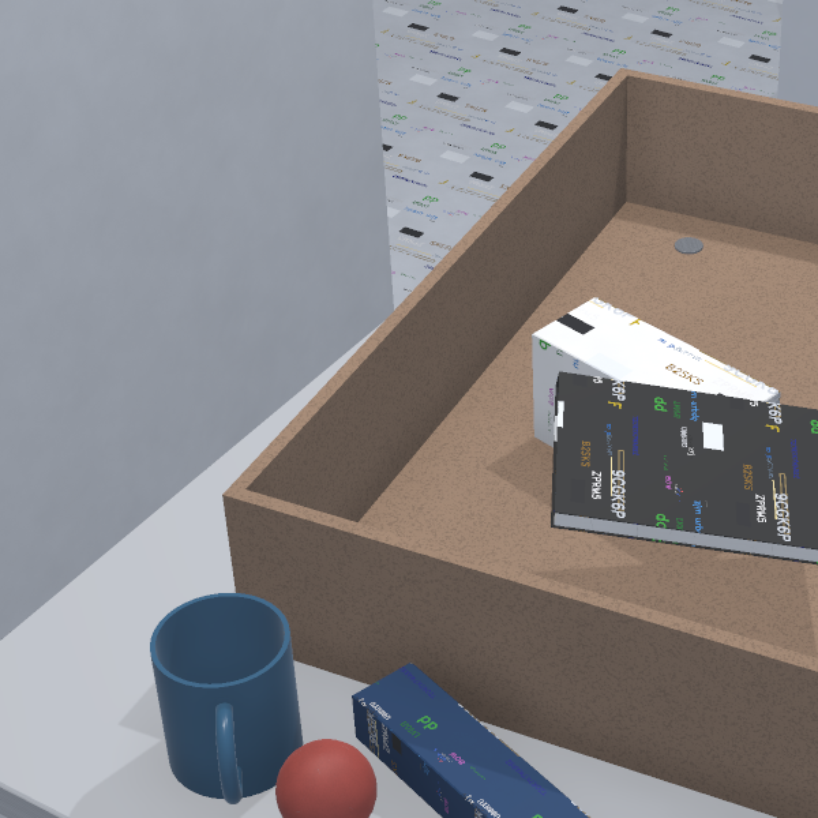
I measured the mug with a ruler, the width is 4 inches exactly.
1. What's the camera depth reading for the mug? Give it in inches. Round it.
about 59 inches
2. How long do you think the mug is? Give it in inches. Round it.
about 6 inches
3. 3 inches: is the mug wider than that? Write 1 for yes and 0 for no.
1
